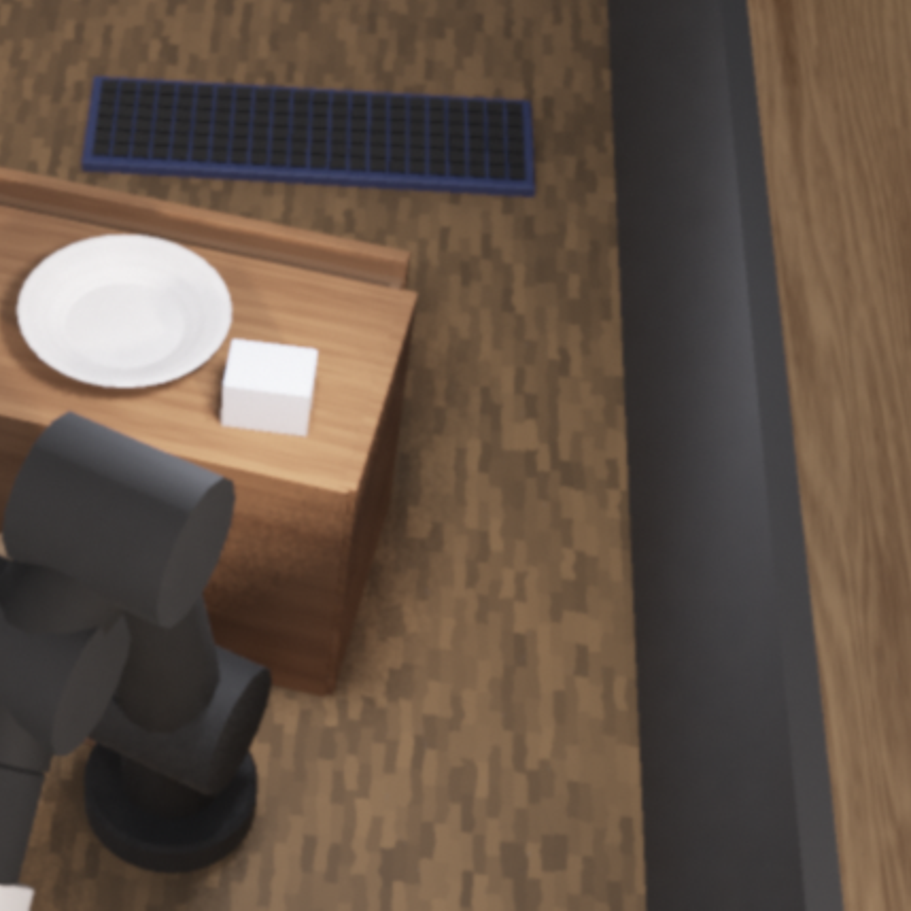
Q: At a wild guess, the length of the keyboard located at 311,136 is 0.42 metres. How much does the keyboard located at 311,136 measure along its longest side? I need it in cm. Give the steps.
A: Distance from the camera ≈ 233.0 cm
Edges: (88, 123), (531, 149)
Size in pixels = √((531 - 88)² + (149 - 123)²) = 444 px
Focal length ≈ 2400 px
Real size = distance from the camera · size in pixels / focal length = 233.0 · 444 / 2400 = 43.1 cm
